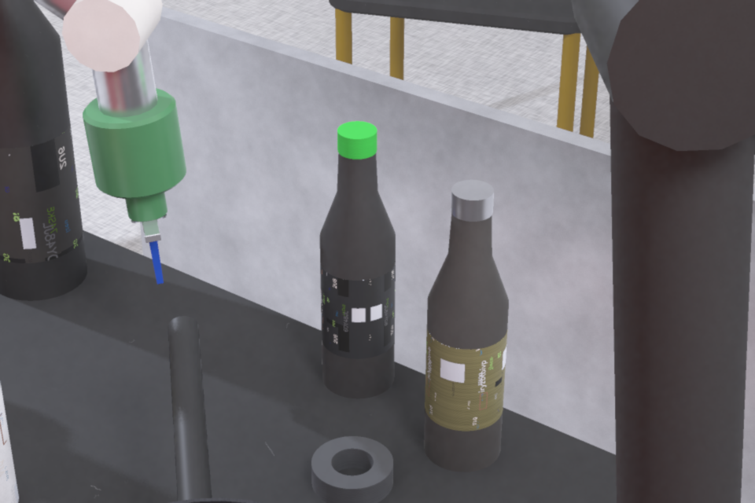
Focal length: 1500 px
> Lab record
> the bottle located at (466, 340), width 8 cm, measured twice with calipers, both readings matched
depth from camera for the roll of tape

Around 158.3 cm.

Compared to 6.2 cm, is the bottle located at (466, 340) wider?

Yes.

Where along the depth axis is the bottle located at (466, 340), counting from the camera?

Around 149.6 cm.

